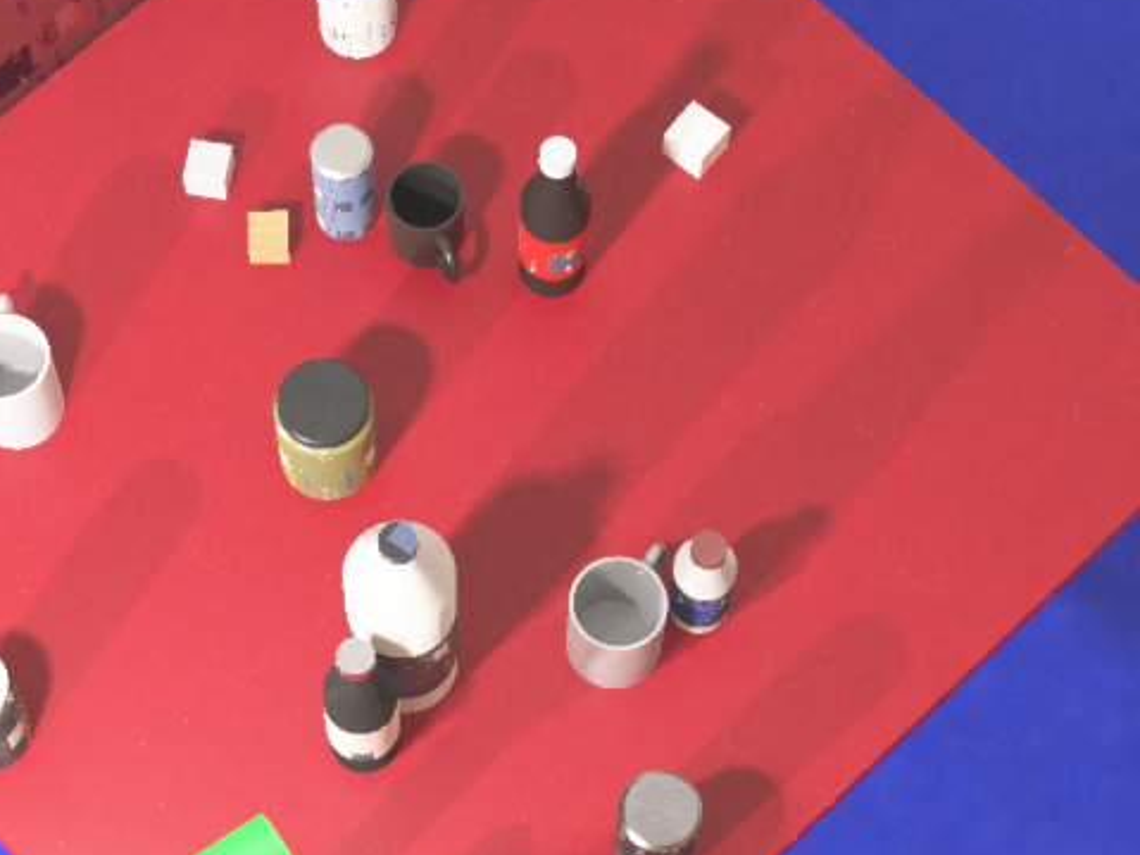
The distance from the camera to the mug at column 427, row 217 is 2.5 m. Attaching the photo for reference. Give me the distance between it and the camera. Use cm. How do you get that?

Distance from the camera ≈ 250.0 cm (your figure)
So the depth is 250.0 cm.
